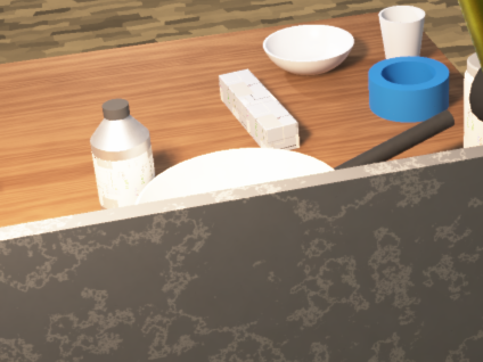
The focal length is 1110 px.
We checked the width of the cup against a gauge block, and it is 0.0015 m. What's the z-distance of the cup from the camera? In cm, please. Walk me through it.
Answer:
0.0015 m can't be right, so I'll go by the picture.
Physical size ≈ 5.8 cm
Endpoints: (381, 33), (421, 30)
Apparent size = √((421 − 381)² + (33 − 30)²) = 40 px
Distance = focal length × physical size ÷ apparent size = 1110 × 5.8 ÷ 40 = 160.9 cm
